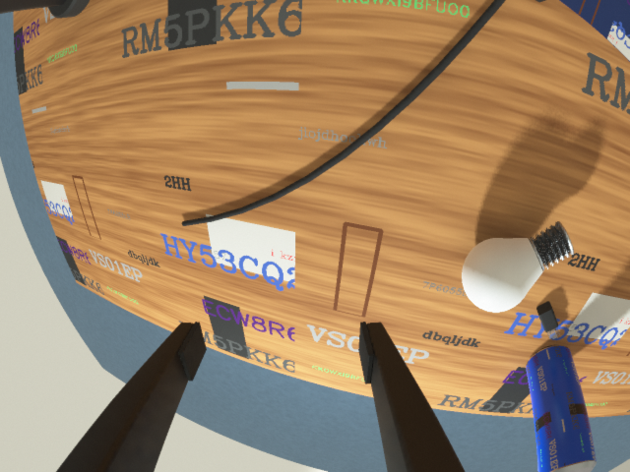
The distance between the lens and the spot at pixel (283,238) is 25.5 centimetres.
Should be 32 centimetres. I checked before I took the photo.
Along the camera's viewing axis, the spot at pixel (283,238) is 32 centimetres out.
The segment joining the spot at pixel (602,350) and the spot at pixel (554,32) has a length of 39.6 centimetres.
